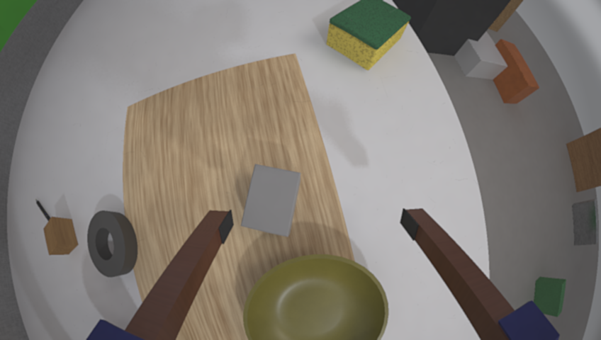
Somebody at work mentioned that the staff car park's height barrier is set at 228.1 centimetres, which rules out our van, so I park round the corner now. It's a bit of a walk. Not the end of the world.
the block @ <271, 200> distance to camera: 13.8 centimetres.
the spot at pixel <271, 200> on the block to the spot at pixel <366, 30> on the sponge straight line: 17.4 centimetres.
